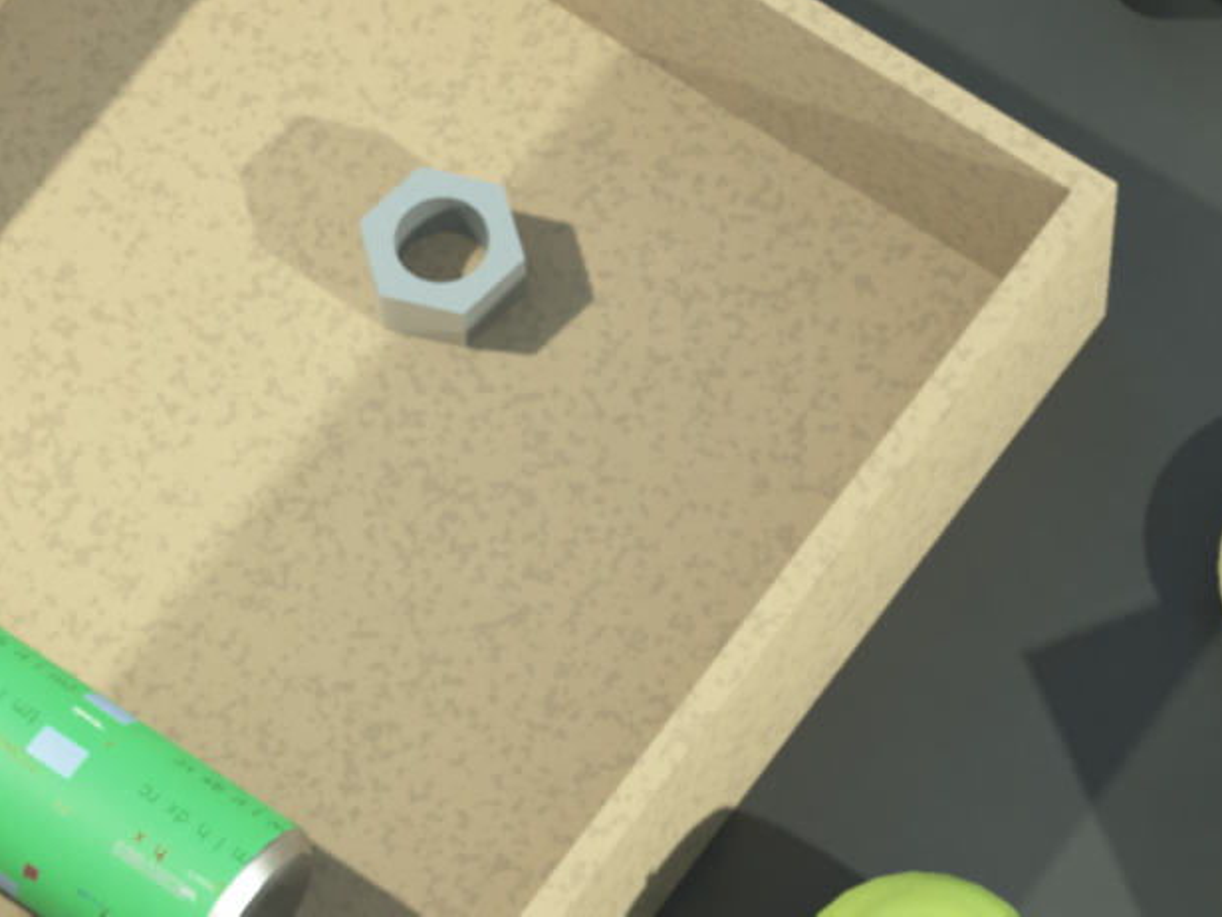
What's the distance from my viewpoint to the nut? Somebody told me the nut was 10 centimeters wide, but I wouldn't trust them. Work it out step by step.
Actual span ~ 3.9 cm
Edge pixels: (371, 277), (516, 236)
Span in the image = sqrt((516 - 371)**2 + (277 - 236)**2) = 151 px
Focal length ~ 6520 px
Depth = focal length * actual span / span in the image = 6520 * 3.9 / 151 = 168.4 cm
